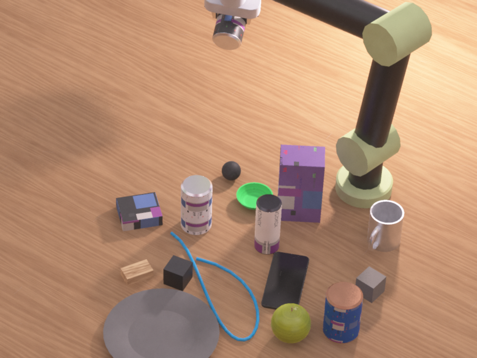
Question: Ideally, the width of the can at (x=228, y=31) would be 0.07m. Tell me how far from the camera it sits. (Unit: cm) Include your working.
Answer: Physical span ≈ 6.5 cm
Opposite edges: (214, 29), (242, 35)
Apparent span = √((242 - 214)² + (35 - 29)²) = 29 px
Focal length ≈ 1690 px
Depth = focal length · physical span / apparent span = 1690 · 6.5 / 29 = 378.8 cm
